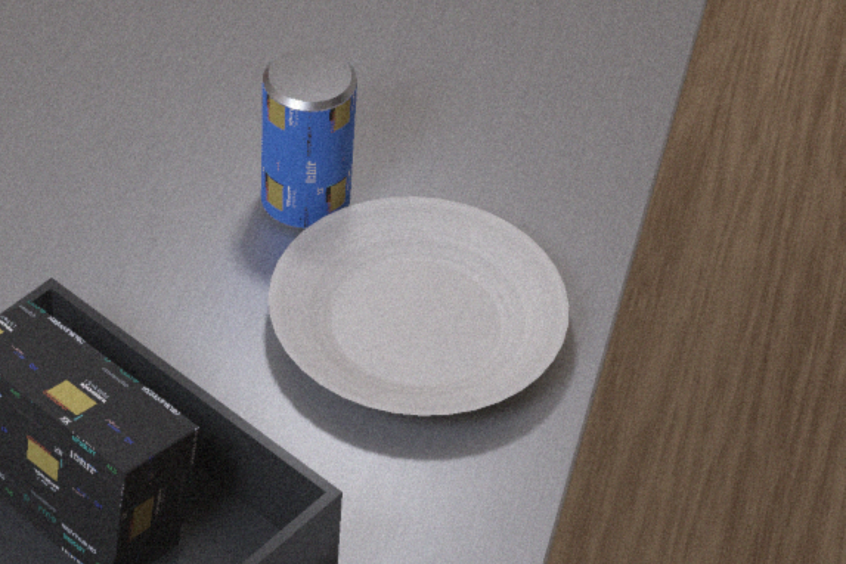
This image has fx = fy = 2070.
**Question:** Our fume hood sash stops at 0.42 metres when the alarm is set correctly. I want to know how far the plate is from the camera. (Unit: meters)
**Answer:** 1.46 metres

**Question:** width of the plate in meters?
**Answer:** 0.21 metres

